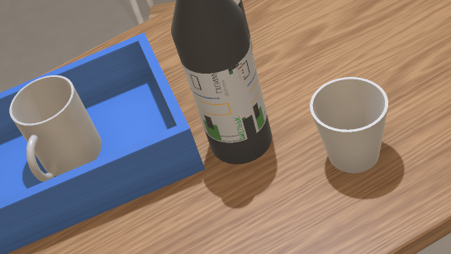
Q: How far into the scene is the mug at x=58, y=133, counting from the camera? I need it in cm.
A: Roughly 73.3 centimetres
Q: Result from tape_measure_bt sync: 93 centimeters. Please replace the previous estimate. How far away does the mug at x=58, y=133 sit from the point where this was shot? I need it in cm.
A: 93 centimetres
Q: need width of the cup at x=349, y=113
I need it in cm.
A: Roughly 9.4 centimetres
